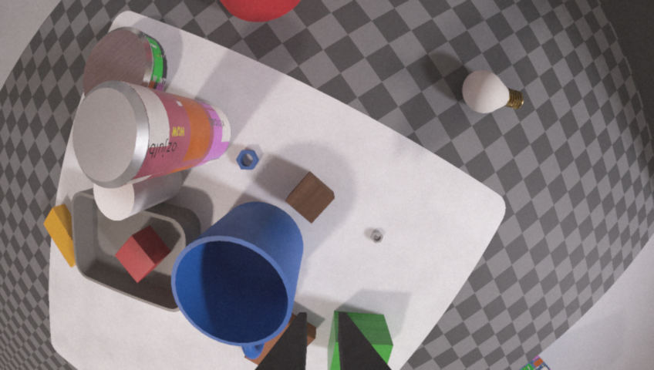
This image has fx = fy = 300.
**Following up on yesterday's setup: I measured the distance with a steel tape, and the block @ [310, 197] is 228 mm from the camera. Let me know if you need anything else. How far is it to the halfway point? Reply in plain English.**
It works out to 114 mm.

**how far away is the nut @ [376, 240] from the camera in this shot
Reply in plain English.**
Depth: 259 mm.

